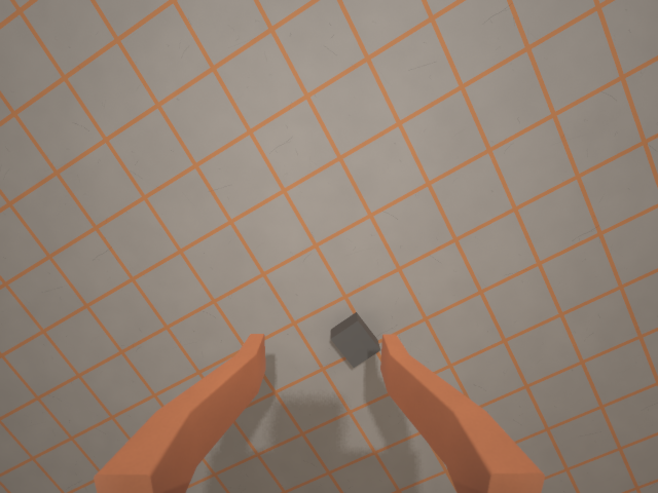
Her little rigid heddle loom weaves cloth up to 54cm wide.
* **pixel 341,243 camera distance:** 22cm
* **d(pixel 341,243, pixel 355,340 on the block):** 8cm
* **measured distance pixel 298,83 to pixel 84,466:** 41cm
